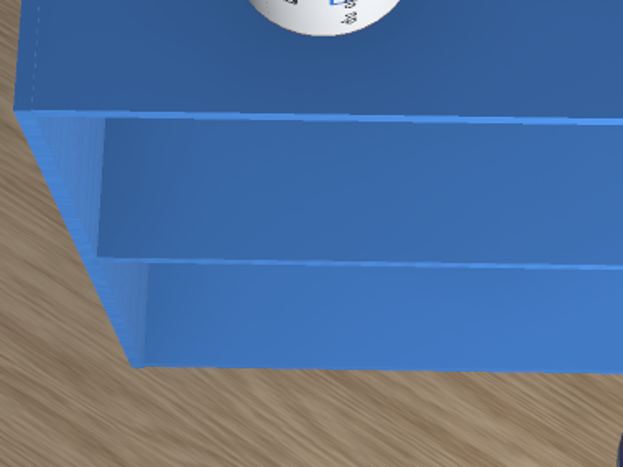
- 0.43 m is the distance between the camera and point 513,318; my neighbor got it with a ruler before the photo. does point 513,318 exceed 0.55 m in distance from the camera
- No
